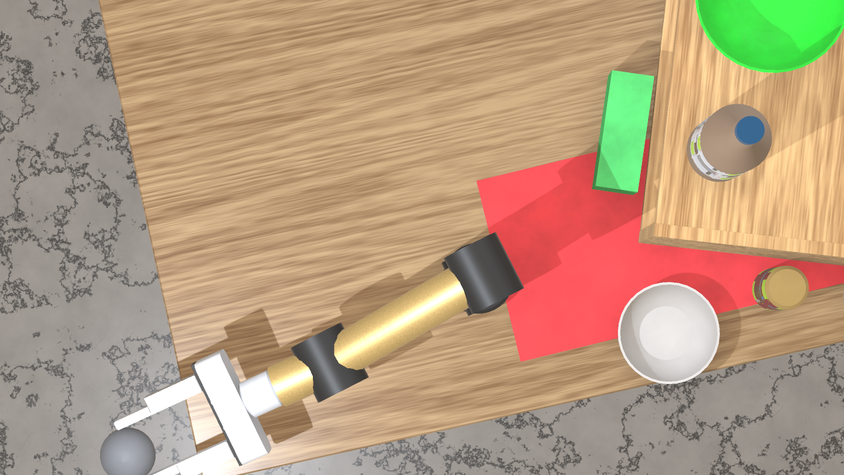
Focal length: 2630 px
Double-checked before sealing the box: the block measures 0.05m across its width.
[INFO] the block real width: 0.05m.
